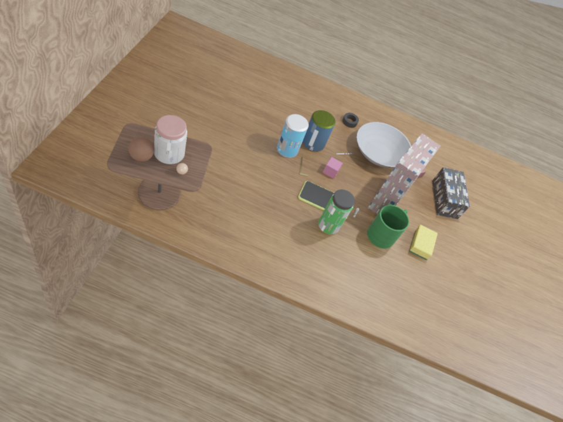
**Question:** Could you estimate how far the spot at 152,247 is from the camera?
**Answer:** 2.268 m

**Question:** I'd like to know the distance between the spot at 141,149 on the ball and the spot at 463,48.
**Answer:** 3.425 m

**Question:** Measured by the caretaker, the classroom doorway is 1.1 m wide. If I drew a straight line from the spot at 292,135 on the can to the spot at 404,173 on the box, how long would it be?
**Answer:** 0.333 m

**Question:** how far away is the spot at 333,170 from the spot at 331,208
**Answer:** 0.21 m

